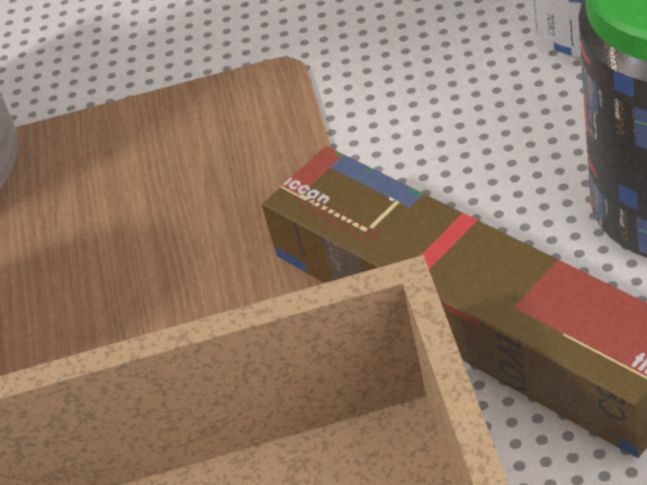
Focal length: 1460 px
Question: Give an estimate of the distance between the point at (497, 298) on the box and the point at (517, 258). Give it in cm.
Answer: Around 2cm, point to point.

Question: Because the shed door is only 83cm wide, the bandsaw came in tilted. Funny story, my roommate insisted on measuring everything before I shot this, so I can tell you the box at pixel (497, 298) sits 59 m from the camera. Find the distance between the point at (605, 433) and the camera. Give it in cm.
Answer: About 57cm from the camera.

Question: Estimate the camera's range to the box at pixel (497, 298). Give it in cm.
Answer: That 59 m doesn't fit this picture. I'd estimate 59cm.

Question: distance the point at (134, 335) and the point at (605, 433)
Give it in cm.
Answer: approx 22cm

